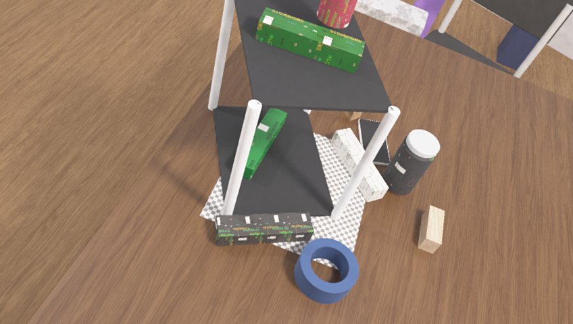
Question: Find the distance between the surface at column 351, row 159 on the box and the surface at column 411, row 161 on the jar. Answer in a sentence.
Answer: I get 14.3 cm.

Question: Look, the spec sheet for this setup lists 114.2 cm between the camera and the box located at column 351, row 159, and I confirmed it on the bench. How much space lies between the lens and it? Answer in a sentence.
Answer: You said it's 114.2 cm.

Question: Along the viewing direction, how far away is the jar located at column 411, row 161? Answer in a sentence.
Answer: It's 106.2 cm away.

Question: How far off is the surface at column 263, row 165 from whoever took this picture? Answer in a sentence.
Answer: The depth is 110.4 cm.

